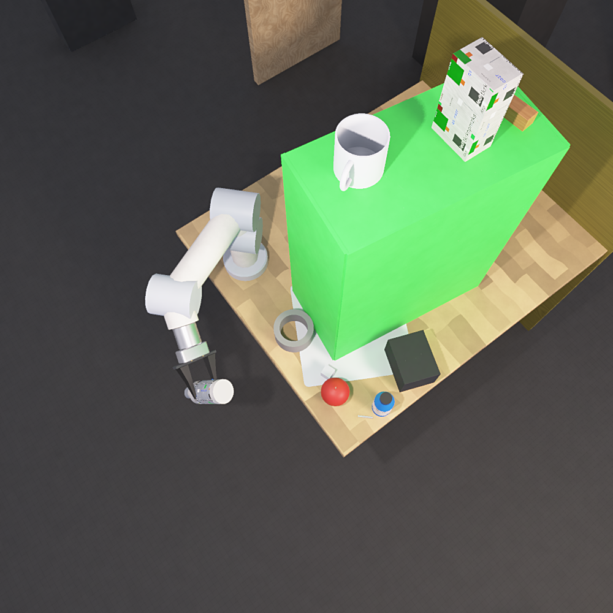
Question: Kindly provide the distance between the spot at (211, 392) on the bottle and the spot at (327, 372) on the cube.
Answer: 32.5cm

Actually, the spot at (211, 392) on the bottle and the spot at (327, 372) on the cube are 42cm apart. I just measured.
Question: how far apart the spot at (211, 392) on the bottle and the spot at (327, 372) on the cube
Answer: 42cm

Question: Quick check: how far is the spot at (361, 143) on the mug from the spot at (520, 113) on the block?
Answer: 38cm

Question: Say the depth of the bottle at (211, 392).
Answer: 164.4cm

